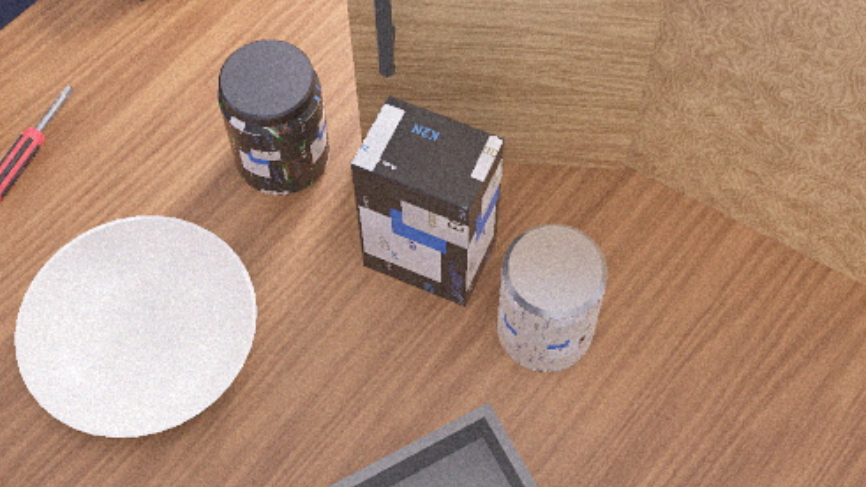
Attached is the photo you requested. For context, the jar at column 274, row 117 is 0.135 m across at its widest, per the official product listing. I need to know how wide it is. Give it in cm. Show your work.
True span ≈ 13.5 cm (as stated)
Answer: 13.5 cm
